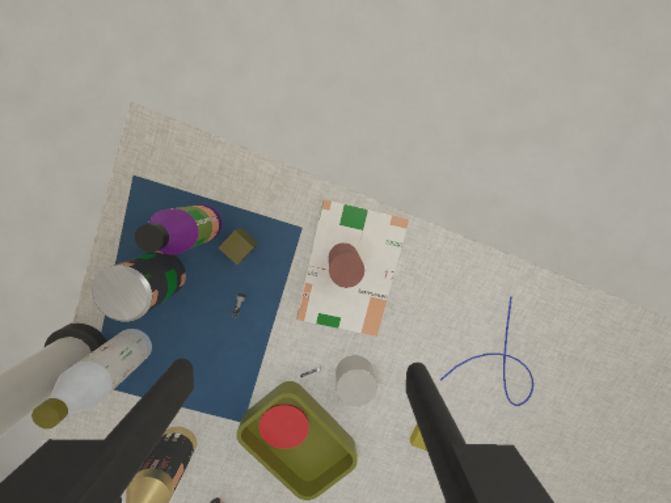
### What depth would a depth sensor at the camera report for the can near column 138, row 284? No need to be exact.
40 cm

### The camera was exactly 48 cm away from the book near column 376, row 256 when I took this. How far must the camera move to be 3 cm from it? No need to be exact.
45 cm

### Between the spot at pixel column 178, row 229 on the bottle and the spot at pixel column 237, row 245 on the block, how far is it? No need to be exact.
10 cm

